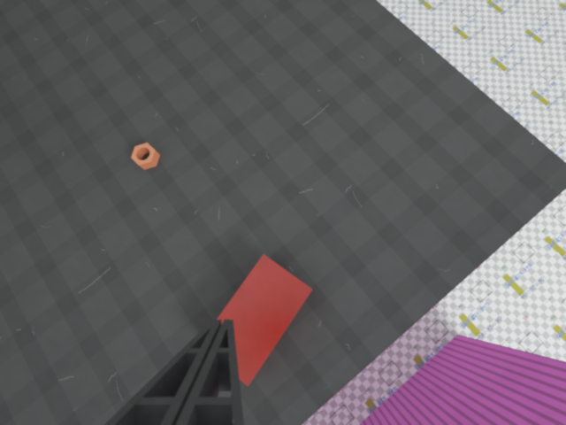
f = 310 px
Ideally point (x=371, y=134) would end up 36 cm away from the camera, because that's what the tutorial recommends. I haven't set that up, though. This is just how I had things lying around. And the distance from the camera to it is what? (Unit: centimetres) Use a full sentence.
The distance between the lens and point (x=371, y=134) is 28.1 cm.
